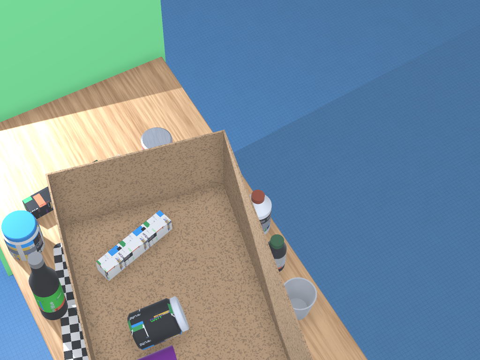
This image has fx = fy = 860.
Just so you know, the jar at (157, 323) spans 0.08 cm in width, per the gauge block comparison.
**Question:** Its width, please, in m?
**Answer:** Roughly 0.08 meters. The 0.08 cm figure must have the wrong number or unit.

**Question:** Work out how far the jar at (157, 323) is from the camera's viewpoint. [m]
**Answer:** That's 1.78 meters.

